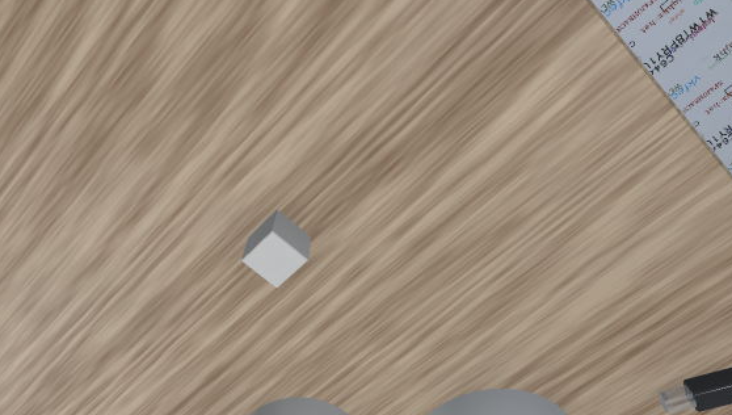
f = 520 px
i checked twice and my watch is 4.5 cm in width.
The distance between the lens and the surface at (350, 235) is 27.1 cm.
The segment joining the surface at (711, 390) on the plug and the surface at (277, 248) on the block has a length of 25.6 cm.
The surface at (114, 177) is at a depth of 24.9 cm.
